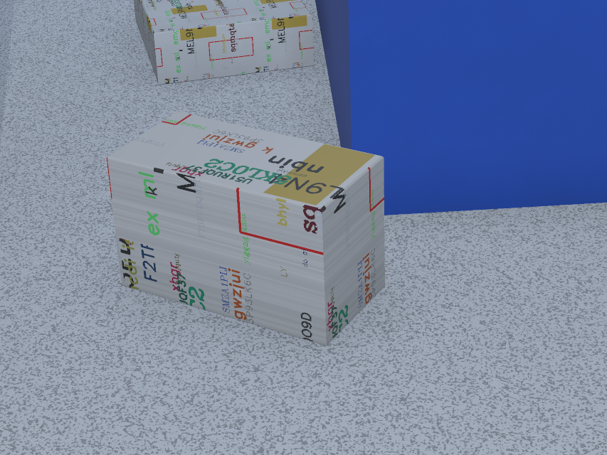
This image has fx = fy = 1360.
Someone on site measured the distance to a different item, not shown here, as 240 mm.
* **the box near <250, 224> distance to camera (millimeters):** 651
